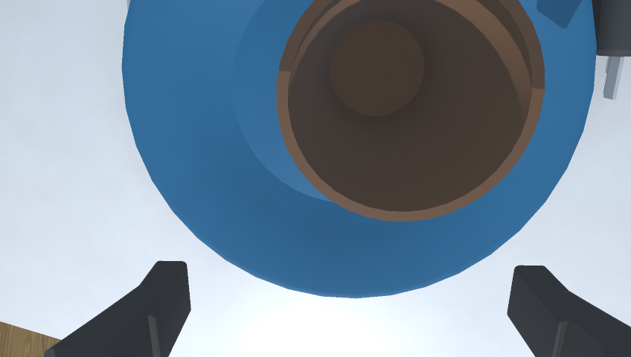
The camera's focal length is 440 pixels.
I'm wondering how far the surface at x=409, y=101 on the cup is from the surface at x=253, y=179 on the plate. 8.1 cm
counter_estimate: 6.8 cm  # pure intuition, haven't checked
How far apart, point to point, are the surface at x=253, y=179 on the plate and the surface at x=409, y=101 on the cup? 8.1 cm
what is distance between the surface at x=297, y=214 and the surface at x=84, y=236 11.6 cm
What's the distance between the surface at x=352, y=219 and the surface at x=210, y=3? 11.6 cm
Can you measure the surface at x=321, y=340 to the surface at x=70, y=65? 19.1 cm
